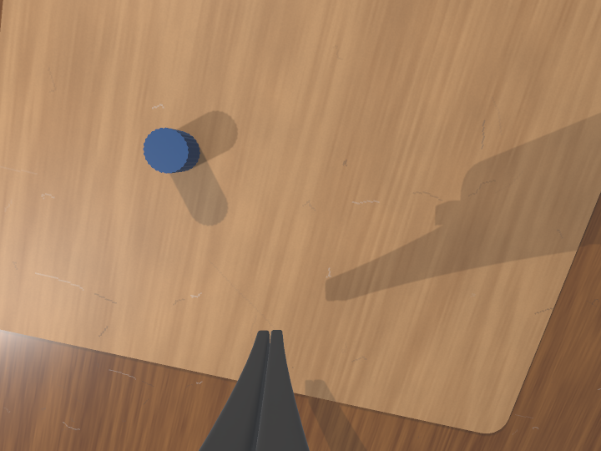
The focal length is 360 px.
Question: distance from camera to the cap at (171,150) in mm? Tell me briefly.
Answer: It's about 152 millimetres away.

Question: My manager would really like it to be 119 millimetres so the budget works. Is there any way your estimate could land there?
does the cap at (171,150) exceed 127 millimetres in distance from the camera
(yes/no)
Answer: yes

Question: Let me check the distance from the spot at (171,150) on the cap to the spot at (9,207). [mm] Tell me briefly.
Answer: I get 92 millimetres.

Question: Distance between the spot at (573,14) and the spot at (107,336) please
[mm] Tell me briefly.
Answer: Looks like 274 millimetres.

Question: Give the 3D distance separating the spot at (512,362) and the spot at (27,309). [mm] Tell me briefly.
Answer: Roughly 257 millimetres.

